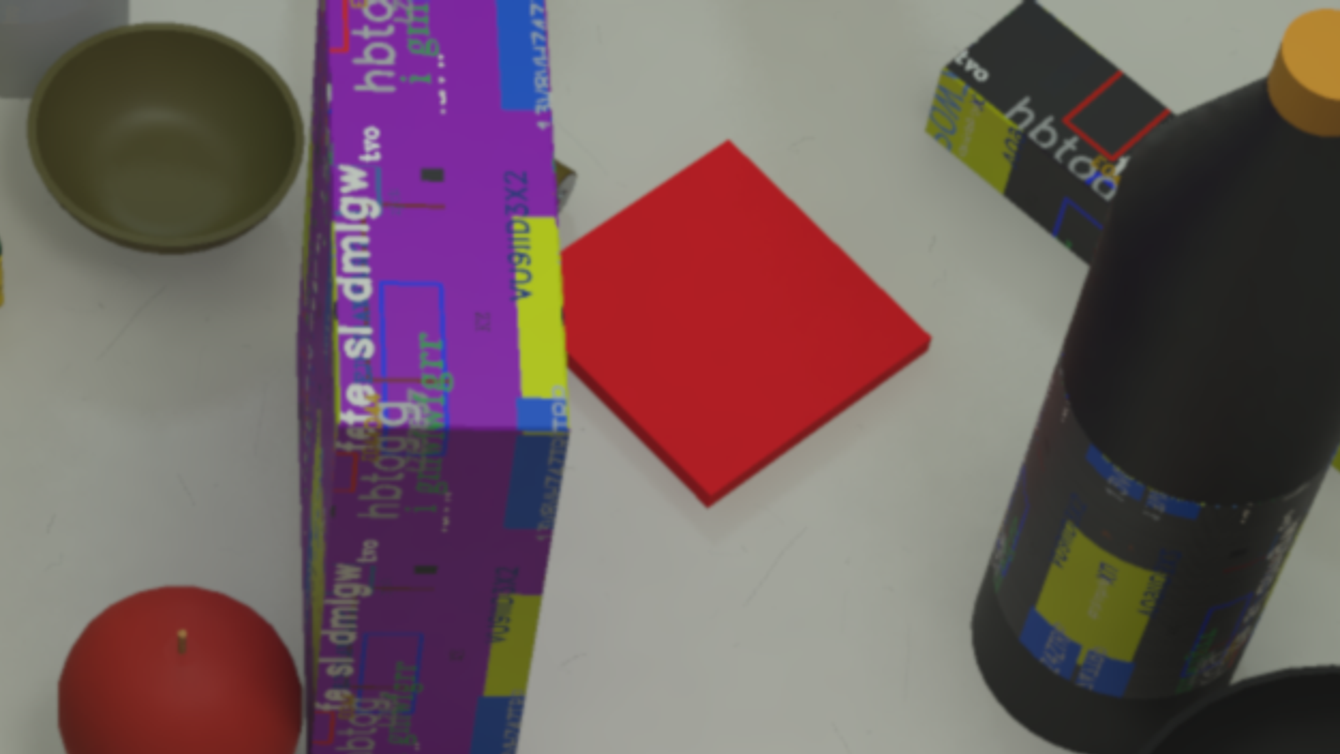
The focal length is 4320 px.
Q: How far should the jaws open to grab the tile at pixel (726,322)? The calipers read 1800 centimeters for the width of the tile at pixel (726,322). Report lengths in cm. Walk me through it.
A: 1800 centimeters can't be right, so I'll go by the picture.
Depth ≈ 144.3 cm
Endpoints: (614, 214), (821, 425)
Size in pixels = √((821 − 614)² + (425 − 214)²) = 296 px
True size = depth × size in pixels ÷ focal length = 144.3 × 296 ÷ 4320 = 9.9 cm
